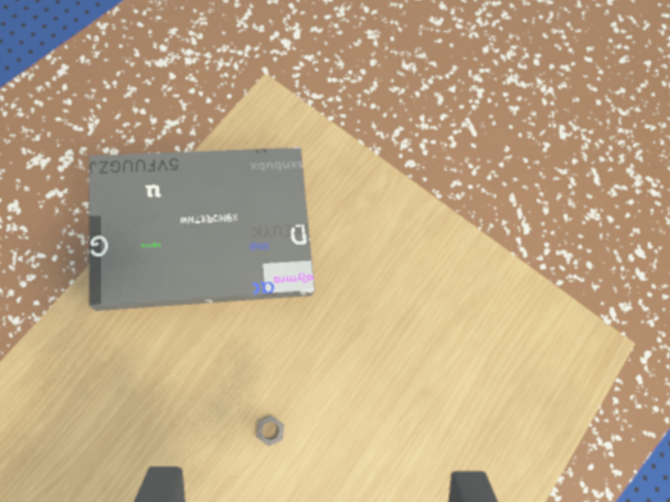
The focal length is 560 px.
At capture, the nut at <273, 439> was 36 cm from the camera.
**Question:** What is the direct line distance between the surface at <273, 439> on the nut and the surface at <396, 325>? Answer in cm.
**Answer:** 12

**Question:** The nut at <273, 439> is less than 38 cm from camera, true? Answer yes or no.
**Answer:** Yes.

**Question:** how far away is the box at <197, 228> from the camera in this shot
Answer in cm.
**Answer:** 38

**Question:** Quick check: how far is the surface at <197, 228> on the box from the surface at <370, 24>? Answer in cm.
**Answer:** 23

